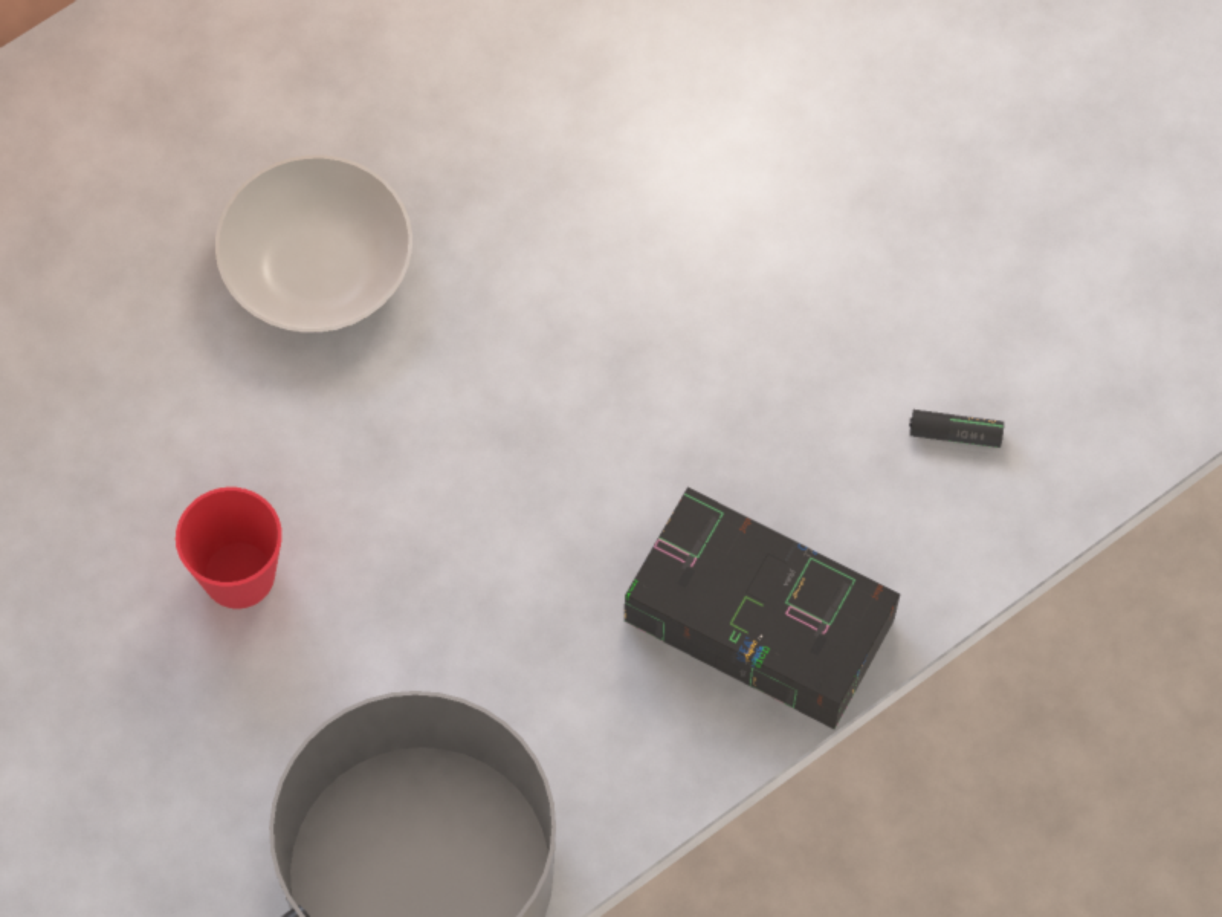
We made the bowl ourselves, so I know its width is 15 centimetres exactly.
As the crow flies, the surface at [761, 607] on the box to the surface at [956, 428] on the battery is 22 centimetres.
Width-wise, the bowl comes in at 15 centimetres.
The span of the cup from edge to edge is 8 centimetres.
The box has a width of 11 centimetres.
